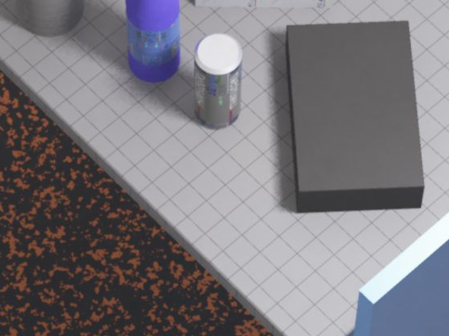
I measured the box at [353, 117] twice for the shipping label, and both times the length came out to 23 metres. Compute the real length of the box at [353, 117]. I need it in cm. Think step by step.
23 metres can't be right, so I'll go by the picture.
Distance ~ 302.0 cm
Edges: (348, 22), (361, 210)
Apparent size = sqrt((361 - 348)**2 + (210 - 22)**2) = 188 px
Focal length ~ 2670 px
Actual size = distance * apparent size / focal length = 302.0 * 188 / 2670 = 21.3 cm
